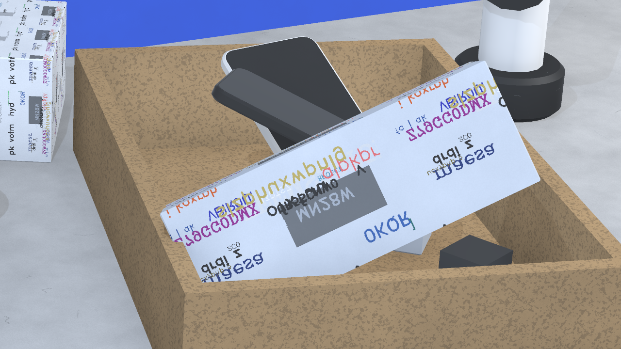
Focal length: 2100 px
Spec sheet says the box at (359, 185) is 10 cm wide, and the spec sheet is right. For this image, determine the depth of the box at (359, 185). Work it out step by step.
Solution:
Actual size = 10.0 cm (as stated)
Edge pixels: (320, 132), (378, 256)
Size in the image = sqrt((378 - 320)**2 + (256 - 132)**2) = 137 px
Distance = focal length * actual size / size in the image = 2100 * 10.0 / 137 = 153.3 cm
